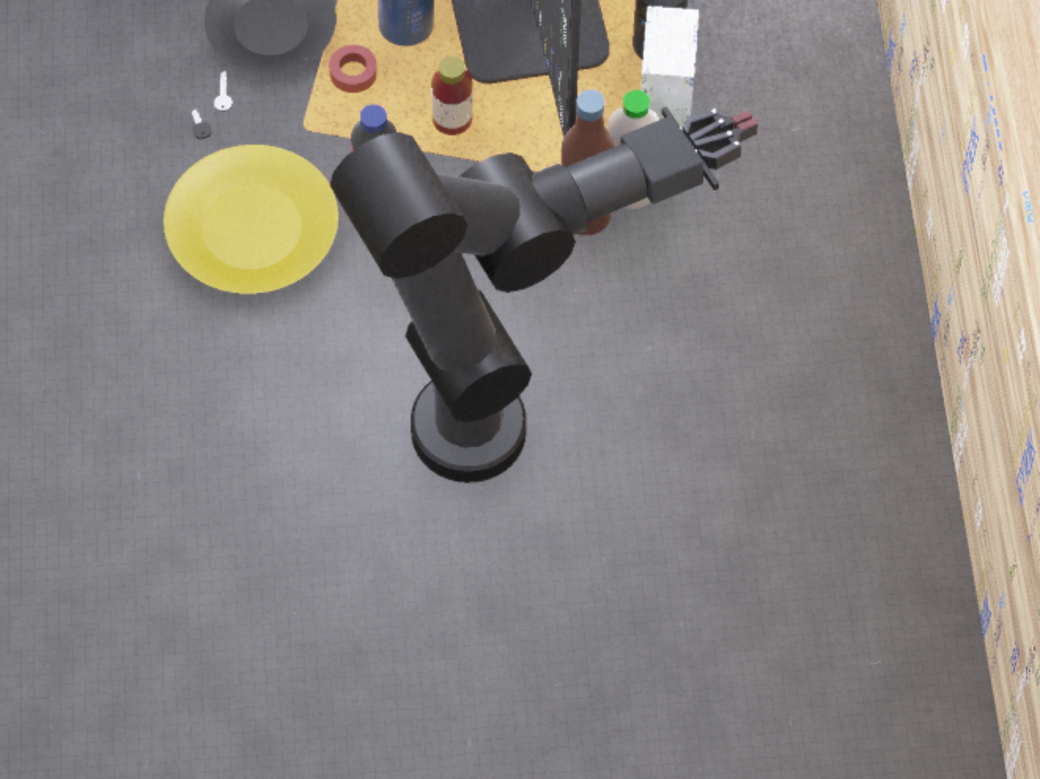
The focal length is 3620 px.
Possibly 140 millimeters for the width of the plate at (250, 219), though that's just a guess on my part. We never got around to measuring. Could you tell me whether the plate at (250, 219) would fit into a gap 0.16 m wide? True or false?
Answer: False
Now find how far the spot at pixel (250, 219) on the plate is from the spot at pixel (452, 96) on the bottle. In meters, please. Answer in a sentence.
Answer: It's about 0.27 m.
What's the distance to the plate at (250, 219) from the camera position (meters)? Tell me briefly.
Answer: Estimated at 4.1 m.
